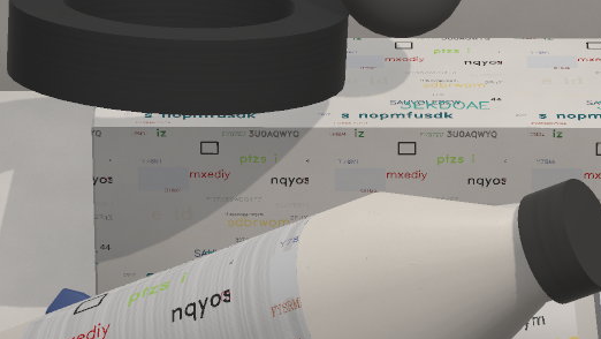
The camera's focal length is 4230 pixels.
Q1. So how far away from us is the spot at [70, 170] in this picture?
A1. 147.4 centimetres.

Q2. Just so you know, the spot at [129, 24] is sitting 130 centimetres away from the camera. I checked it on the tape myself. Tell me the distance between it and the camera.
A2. It's 130 centimetres, as stated.

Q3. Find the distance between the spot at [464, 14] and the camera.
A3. That's 145.2 centimetres.

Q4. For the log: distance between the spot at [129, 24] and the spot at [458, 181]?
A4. It comes to 12.5 centimetres.

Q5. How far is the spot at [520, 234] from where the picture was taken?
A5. It's 106.5 centimetres away.

